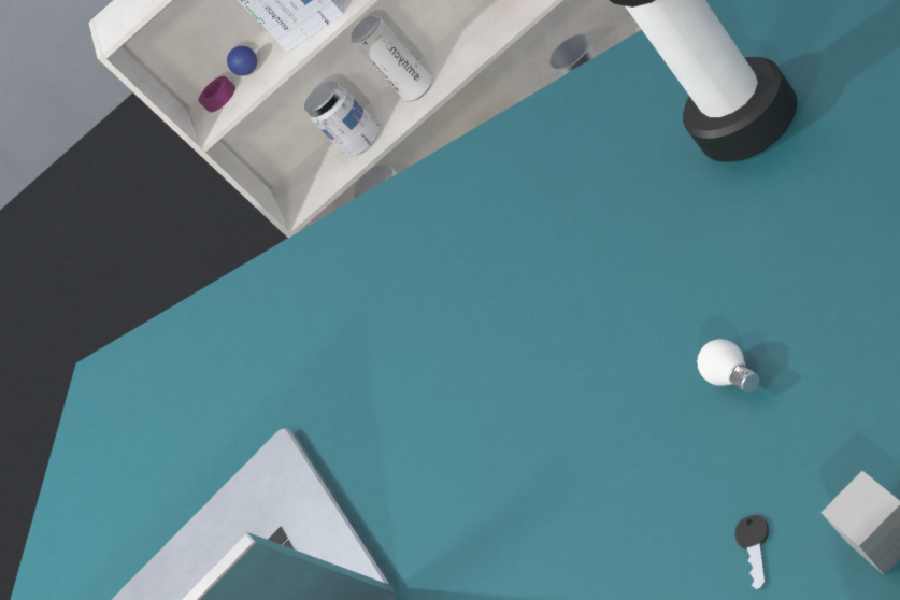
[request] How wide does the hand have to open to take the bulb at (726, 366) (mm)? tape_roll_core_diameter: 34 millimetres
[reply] 26 millimetres
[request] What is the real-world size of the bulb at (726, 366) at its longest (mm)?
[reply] 41 millimetres
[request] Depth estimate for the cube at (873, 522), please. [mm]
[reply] 679 millimetres
